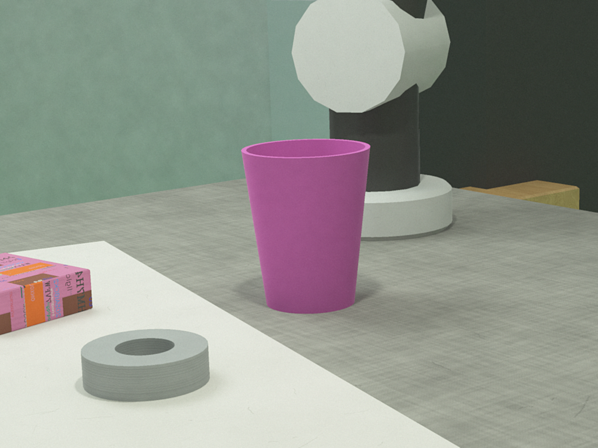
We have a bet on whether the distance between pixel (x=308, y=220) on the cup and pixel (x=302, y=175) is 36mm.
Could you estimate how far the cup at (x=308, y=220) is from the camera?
About 808mm
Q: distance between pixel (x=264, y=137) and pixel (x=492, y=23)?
About 1010mm
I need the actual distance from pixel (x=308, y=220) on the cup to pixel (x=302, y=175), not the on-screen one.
About 29mm
